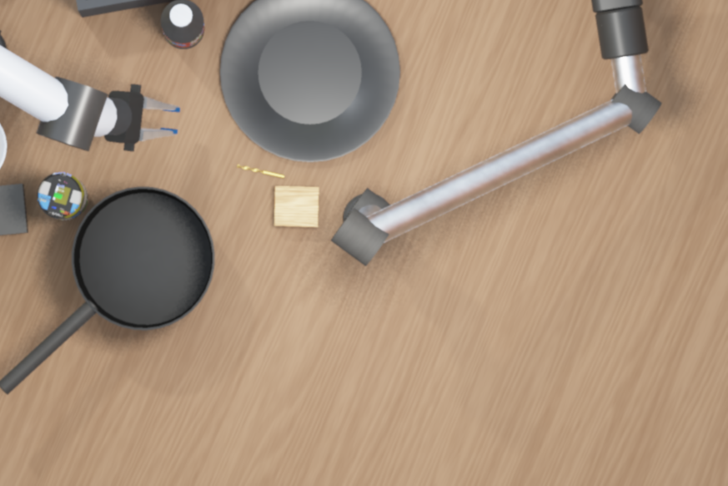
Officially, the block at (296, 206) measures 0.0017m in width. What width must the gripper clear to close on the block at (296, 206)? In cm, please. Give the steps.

0.0017m can't be right, so I'll go by the picture.
Distance ≈ 447.2 cm
Edge pixels: (275, 206), (318, 207)
Span in pixels = √((318 − 275)² + (207 − 206)²) = 43 px
Focal length ≈ 3150 px
Actual span = distance × span in pixels ÷ focal length = 447.2 × 43 ÷ 3150 = 6.1 cm
